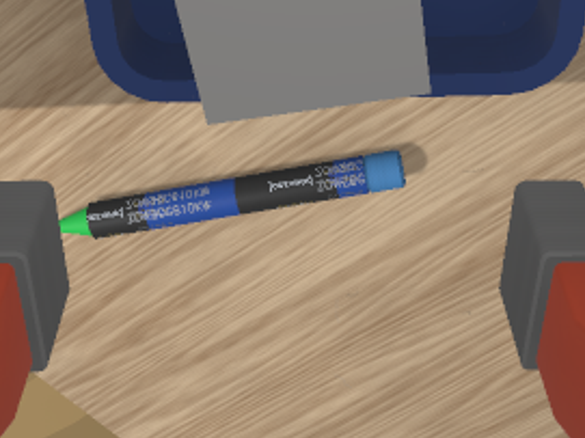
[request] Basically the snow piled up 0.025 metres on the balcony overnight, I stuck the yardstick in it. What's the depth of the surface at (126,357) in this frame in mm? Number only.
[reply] 348
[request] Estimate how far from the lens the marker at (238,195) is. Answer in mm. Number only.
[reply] 289
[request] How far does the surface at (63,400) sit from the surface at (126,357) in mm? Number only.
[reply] 38
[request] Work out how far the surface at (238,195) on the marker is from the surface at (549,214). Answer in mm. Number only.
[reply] 165
